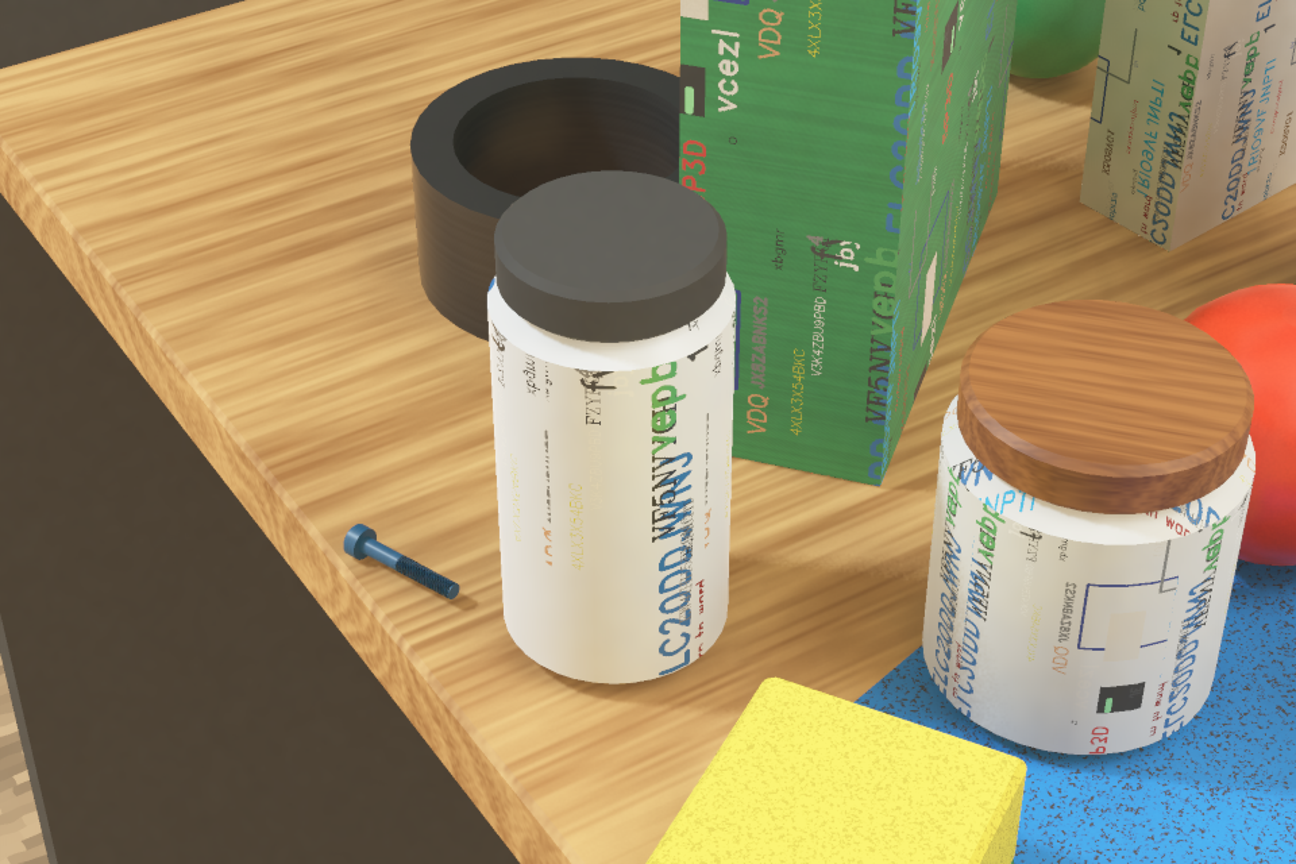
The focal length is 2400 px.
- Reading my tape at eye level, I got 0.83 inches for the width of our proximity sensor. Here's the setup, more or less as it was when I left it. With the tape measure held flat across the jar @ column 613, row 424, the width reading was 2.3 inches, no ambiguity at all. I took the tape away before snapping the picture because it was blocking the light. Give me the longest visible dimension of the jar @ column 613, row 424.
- 5.2 inches.
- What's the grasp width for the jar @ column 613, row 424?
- 2.3 inches.
